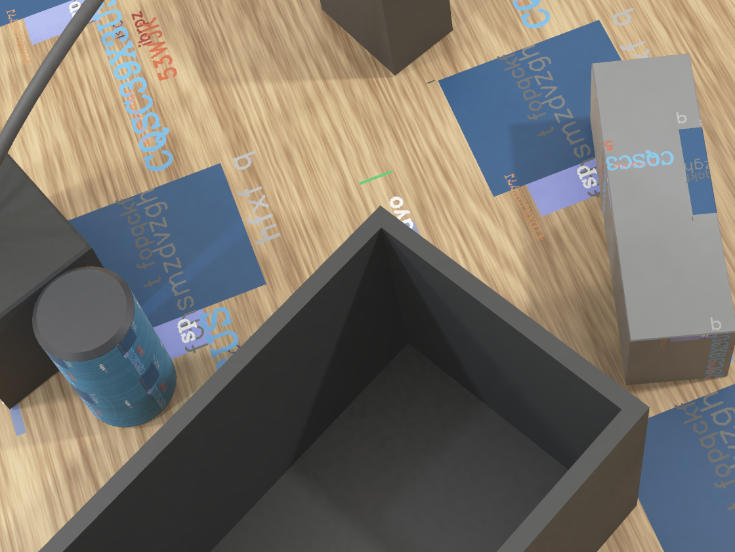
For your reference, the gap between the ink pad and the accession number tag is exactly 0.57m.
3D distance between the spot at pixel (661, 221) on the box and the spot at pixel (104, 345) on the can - 0.37m
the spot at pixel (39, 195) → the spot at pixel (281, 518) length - 0.27m
